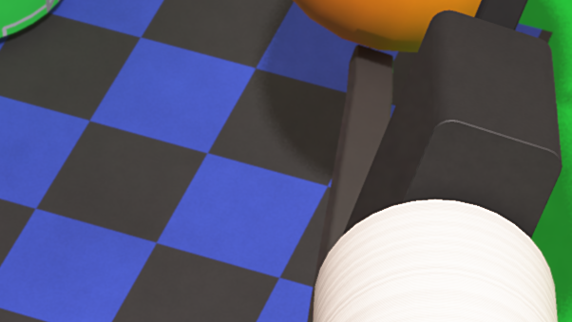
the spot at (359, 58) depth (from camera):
30.5 inches
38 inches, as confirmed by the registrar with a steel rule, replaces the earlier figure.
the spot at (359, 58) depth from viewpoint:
38 inches
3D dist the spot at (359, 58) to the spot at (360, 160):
2 inches
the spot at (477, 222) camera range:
28.8 inches
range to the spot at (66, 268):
42.4 inches
